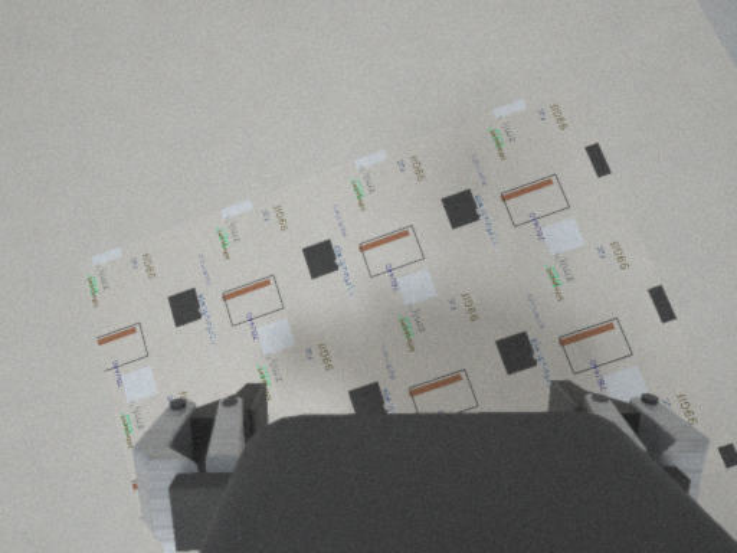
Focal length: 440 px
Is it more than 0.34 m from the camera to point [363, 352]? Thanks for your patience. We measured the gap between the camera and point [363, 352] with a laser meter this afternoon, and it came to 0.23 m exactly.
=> No.
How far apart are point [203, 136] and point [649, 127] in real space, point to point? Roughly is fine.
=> ~0.24 m.
